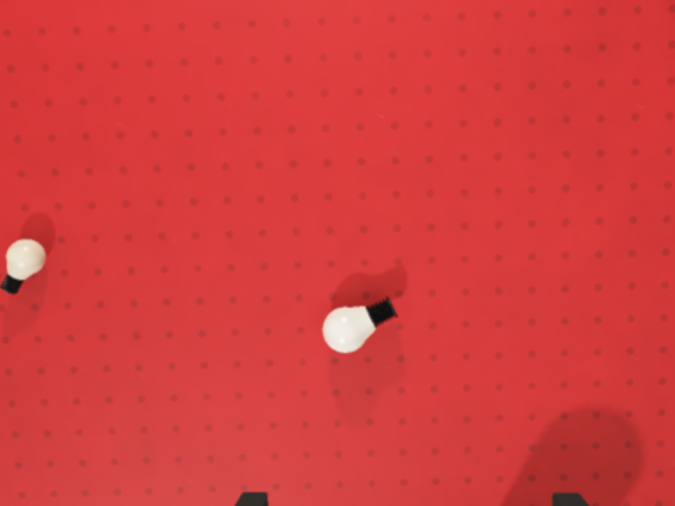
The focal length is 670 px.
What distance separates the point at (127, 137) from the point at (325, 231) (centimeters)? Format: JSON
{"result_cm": 14.8}
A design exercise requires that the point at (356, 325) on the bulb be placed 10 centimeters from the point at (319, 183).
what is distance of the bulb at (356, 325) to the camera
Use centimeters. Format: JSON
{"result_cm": 43.8}
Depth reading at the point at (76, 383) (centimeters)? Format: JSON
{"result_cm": 47.6}
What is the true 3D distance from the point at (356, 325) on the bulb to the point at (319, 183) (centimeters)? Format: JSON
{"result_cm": 9.9}
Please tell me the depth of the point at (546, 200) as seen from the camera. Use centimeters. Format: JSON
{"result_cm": 45.2}
